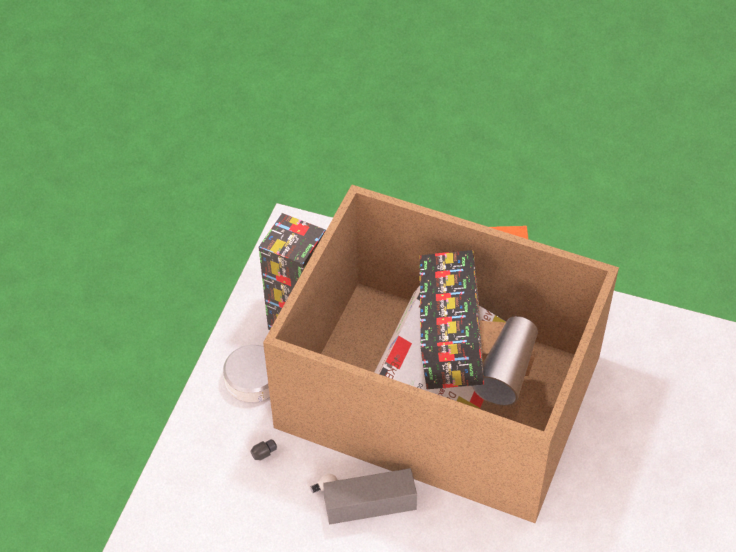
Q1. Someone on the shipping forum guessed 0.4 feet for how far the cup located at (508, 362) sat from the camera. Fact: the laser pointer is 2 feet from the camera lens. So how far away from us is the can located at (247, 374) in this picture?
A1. I'd say 6.7 feet.

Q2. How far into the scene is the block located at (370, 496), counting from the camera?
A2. 6.3 feet, roughly.

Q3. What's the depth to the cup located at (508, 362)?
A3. The camera is 6.2 feet from the cup located at (508, 362).

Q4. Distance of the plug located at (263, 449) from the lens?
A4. 6.5 feet from the camera.

